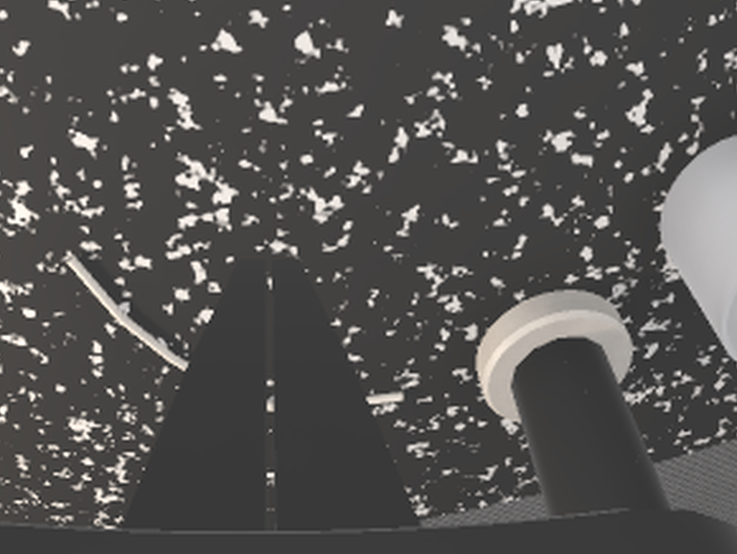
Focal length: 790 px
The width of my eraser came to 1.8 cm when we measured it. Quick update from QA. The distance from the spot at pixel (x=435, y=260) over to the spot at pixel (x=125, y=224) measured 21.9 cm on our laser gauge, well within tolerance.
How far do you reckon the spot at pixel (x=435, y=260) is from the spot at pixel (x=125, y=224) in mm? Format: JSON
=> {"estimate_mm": 219}
